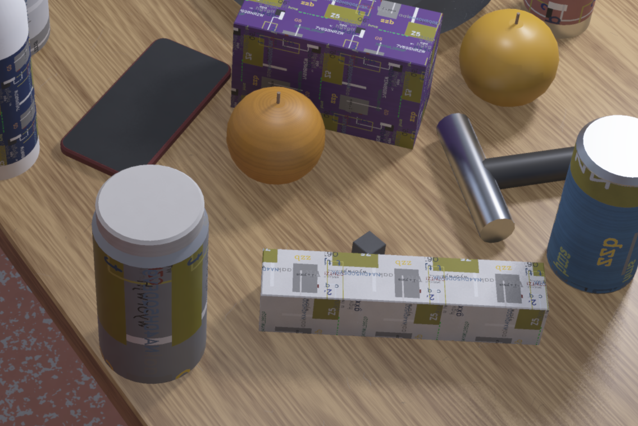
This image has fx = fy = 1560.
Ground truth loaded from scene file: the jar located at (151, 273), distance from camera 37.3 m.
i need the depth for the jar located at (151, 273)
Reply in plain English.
About 37.3 inches, going by the photo. Is 37.3 m a typo?
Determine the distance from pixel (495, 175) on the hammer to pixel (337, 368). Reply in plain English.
Estimated: 8.1 inches.
